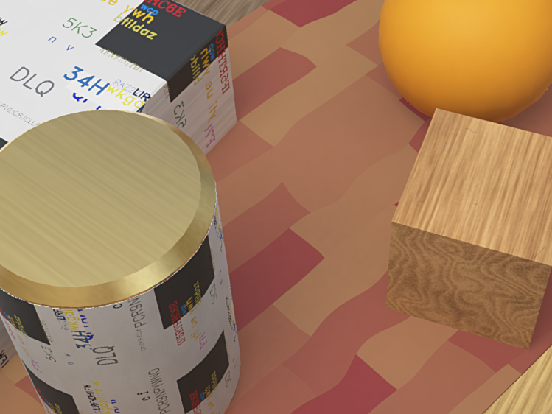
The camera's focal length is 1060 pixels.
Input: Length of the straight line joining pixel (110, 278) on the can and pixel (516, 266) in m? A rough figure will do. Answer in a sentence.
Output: Between pixel (110, 278) on the can and pixel (516, 266), the distance is 0.14 m.
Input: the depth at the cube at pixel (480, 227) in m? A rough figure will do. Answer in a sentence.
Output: Measured from the camera, the cube at pixel (480, 227) is 0.36 m away.
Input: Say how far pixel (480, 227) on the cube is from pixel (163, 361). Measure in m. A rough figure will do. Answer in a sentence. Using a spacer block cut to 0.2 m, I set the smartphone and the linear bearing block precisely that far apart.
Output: In the real scene, pixel (480, 227) on the cube and pixel (163, 361) are separated by 0.12 m, point to point.
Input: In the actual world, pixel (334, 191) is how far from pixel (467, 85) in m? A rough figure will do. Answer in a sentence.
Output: The direct distance between pixel (334, 191) and pixel (467, 85) works out to 0.07 m.
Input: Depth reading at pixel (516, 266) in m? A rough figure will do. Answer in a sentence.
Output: Pixel (516, 266) sits 0.36 m from the camera.
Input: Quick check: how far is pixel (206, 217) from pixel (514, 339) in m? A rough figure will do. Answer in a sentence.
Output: As the crow flies, pixel (206, 217) to pixel (514, 339) is 0.15 m.
